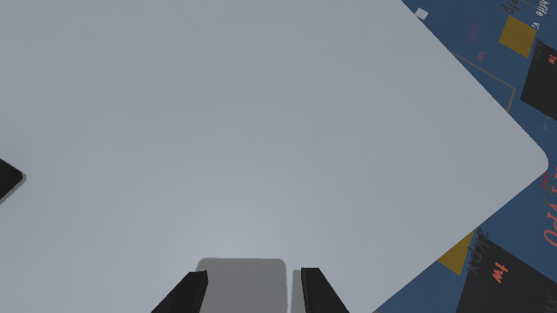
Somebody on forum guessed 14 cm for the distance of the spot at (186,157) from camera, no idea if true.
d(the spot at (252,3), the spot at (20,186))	18 cm
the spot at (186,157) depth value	15 cm
